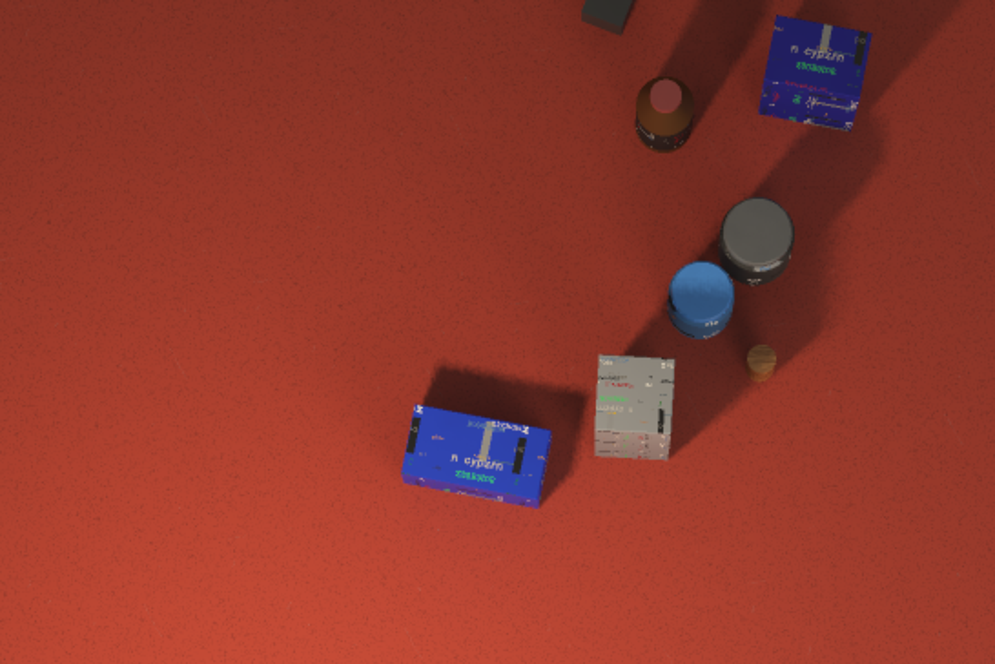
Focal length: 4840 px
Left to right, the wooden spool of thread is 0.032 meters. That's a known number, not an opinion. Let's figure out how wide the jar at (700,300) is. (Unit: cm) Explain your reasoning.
Depth ~ 462.2 cm
Edges: (667, 300), (733, 300)
Size in the image = 733 - 667 = 66 px
Physical size = depth * size in the image / focal length = 462.2 * 66 / 4840 = 6.3 cm
